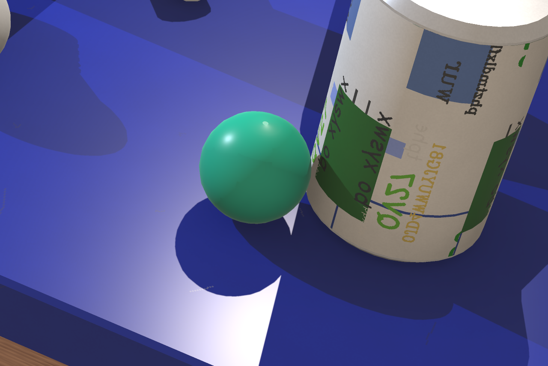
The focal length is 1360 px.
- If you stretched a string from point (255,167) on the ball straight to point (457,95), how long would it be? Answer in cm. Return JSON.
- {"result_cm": 7.9}
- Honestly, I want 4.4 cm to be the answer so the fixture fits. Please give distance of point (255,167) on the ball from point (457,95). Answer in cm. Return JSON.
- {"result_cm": 7.9}
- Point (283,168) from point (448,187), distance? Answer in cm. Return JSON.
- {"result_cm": 6.1}
